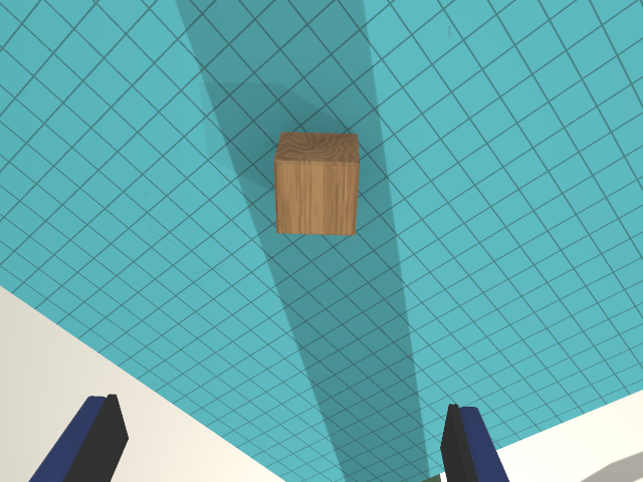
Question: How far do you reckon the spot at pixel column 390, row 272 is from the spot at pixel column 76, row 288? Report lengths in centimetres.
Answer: They're about 19.1 cm apart.

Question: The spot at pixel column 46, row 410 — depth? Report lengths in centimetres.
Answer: I'd say 146.5 cm.

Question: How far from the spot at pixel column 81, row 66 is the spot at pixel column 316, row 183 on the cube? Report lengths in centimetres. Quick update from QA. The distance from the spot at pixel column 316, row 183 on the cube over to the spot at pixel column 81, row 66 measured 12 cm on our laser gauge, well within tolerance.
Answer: Using the given value, 12 cm.

